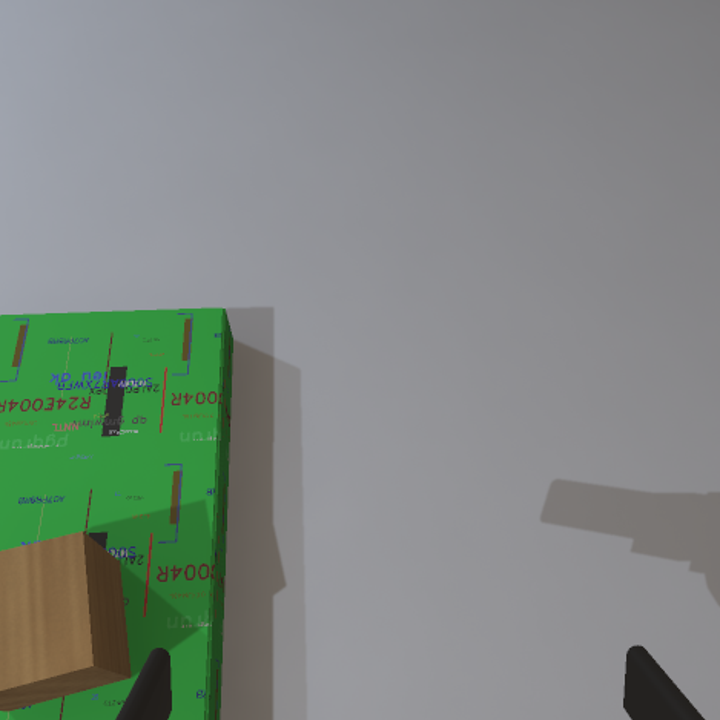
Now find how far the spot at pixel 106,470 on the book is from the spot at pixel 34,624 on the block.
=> 6.7 centimeters
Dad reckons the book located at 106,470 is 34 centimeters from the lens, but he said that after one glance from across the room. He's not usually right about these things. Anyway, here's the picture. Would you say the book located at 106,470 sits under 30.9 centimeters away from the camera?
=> yes
